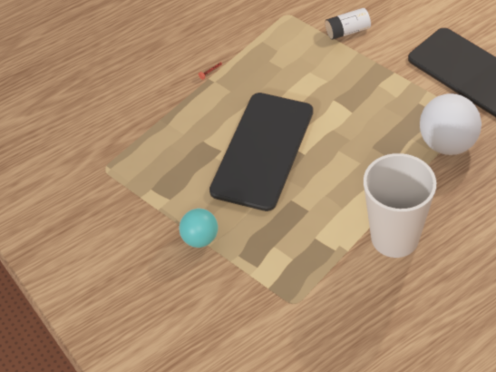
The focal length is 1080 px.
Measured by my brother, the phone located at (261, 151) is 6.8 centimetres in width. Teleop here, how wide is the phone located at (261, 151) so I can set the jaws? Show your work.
Physical size = 6.8 cm (from the question)
No estimate is needed, so the answer is 6.8 cm.
